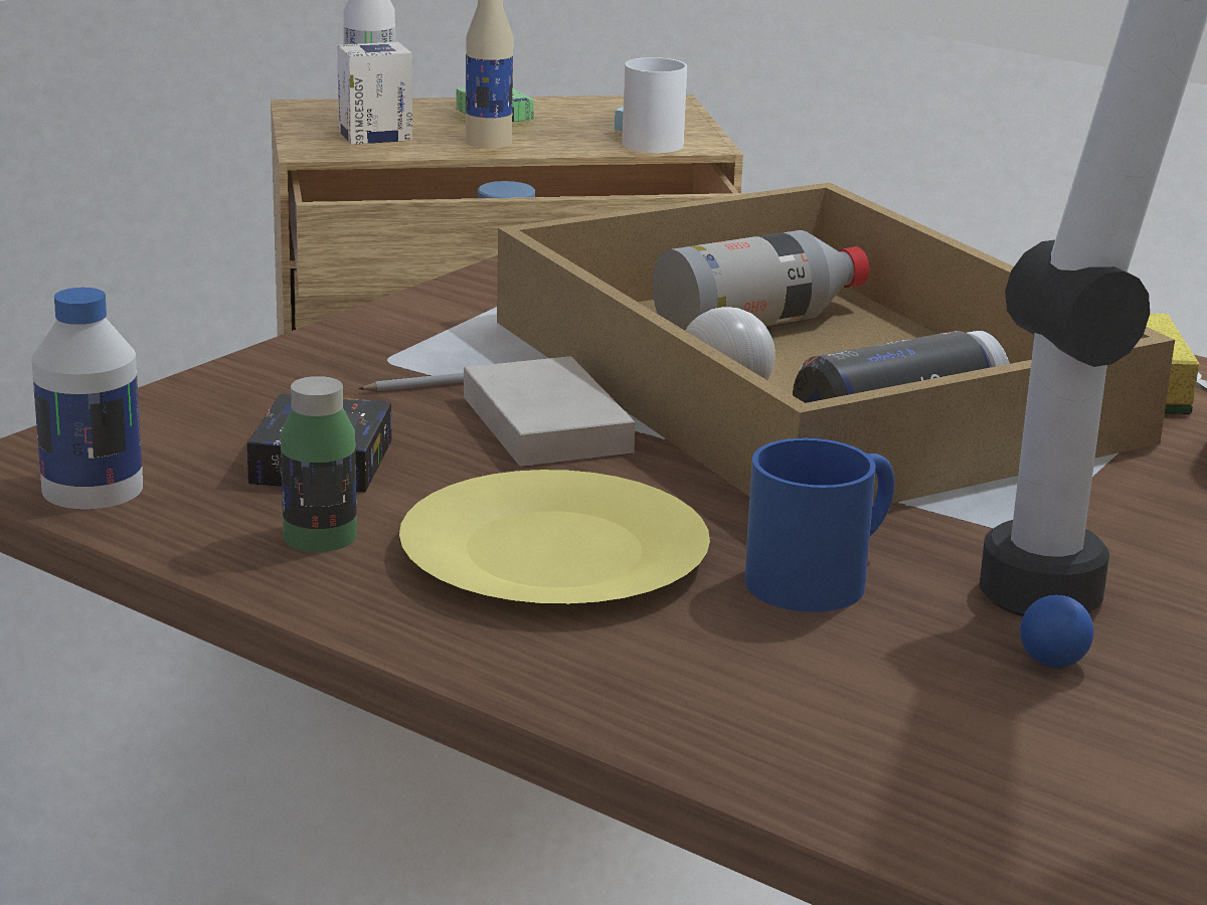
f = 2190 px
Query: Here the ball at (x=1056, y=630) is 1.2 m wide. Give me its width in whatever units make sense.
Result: About 0.039 m, going by the photo. Is 1.2 m a typo?
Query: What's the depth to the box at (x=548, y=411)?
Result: roughly 1.438 m
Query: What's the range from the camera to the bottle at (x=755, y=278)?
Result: roughly 1.611 m
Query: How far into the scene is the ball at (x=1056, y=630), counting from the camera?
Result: roughly 1.165 m
